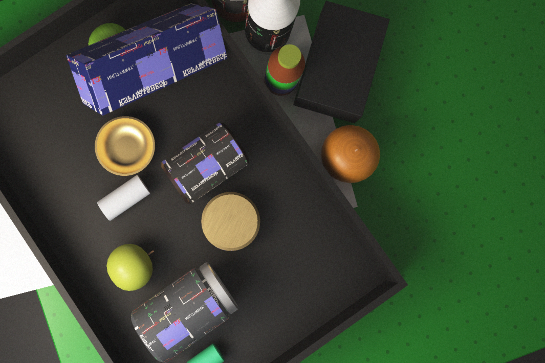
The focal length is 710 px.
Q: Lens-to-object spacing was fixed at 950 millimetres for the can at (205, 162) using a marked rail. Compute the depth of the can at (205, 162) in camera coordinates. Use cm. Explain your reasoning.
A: Depth ≈ 95.0 cm (from the question)
Answer: 95.0 cm
